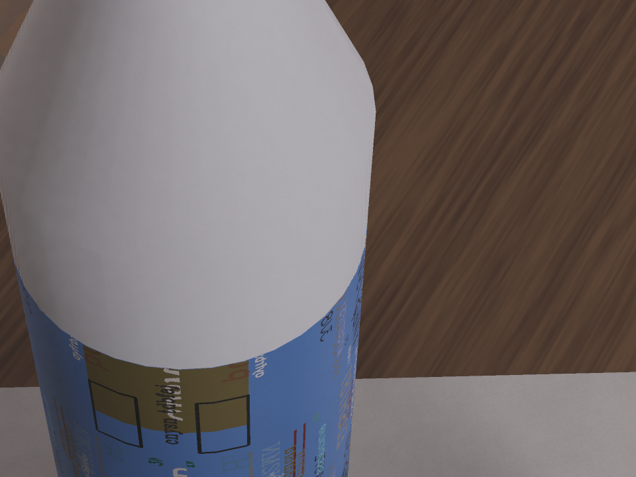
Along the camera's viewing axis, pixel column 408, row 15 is 610 millimeters out.
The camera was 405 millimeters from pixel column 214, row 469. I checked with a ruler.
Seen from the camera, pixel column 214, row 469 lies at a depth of 405 millimeters.
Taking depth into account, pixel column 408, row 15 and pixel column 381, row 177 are 79 millimeters apart.
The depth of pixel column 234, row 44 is 317 millimeters.
